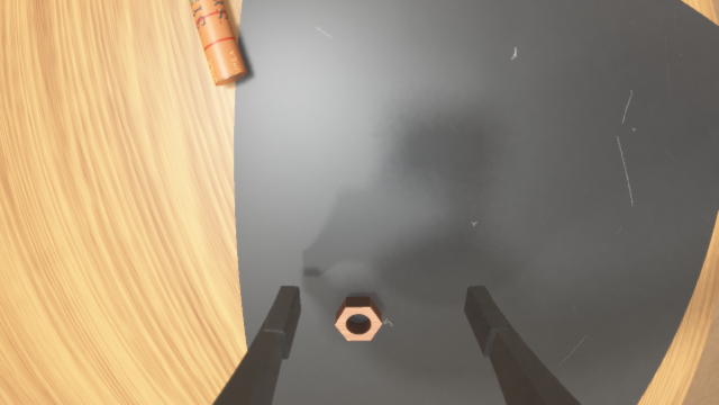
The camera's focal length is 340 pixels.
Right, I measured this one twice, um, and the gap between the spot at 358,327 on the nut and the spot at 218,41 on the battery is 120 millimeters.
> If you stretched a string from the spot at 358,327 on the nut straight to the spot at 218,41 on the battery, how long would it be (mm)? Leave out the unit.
120
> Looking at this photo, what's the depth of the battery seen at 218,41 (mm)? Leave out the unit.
98
